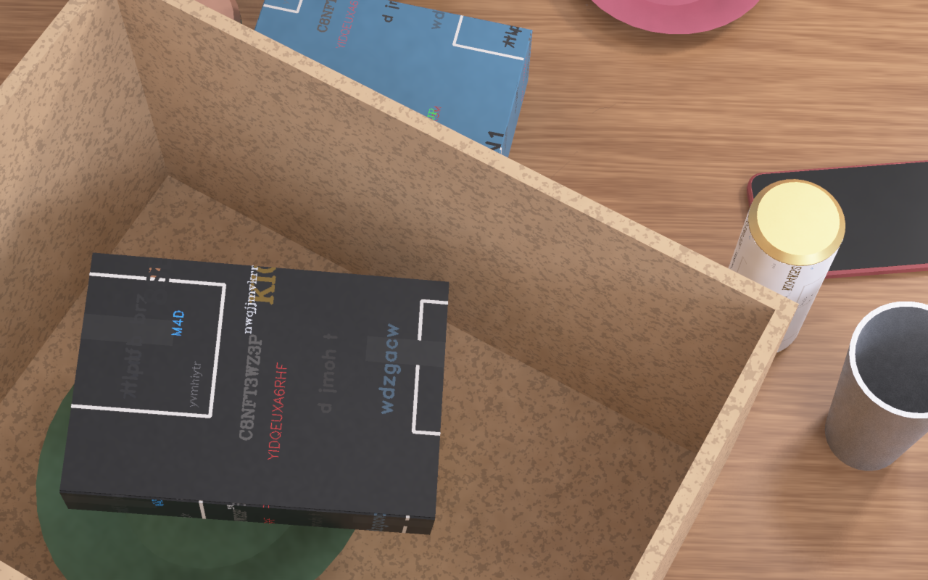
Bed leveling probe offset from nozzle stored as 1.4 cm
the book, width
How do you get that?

Distance from the camera ≈ 87.6 cm
Edge pixels: (246, 521), (266, 267)
Size in the image = √((266 - 246)² + (521 - 267)²) = 255 px
Focal length ≈ 1720 px
Actual size = distance from the camera × size in the image / focal length = 87.6 × 255 / 1720 = 13.0 cm
